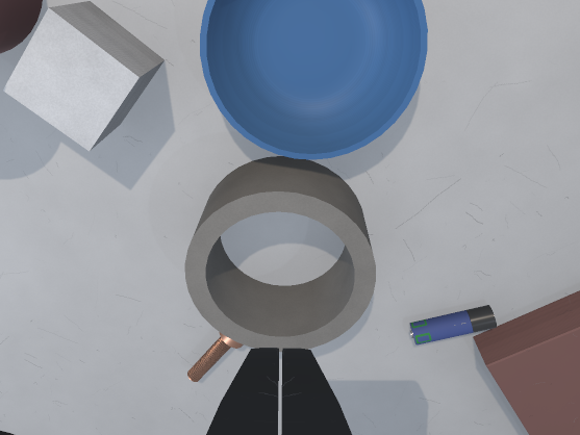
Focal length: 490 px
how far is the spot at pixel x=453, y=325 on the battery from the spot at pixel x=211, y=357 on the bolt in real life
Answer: That's roughly 15 cm.
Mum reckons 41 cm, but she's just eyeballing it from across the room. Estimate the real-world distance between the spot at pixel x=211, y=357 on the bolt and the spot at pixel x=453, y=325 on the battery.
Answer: Approximately 15 cm.
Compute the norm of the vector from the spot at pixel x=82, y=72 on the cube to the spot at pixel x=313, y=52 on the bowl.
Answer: Close to 11 cm.
